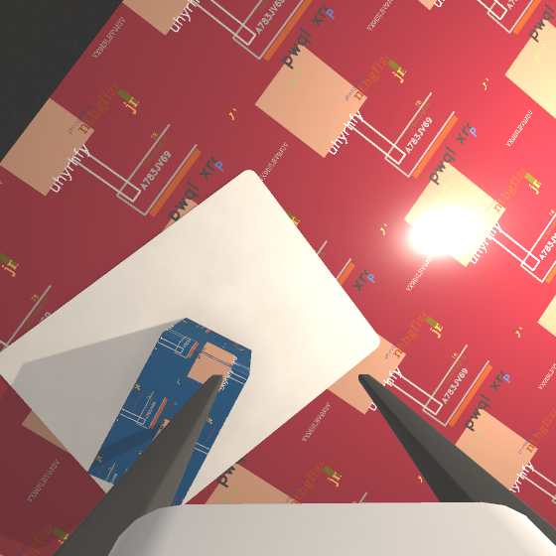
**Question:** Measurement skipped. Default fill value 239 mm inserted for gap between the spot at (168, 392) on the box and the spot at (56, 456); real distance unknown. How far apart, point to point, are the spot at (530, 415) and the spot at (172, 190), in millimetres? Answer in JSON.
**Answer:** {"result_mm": 504}

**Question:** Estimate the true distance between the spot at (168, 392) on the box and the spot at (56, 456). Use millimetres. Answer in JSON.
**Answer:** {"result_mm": 187}

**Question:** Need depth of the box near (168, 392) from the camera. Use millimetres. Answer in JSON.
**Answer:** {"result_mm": 207}

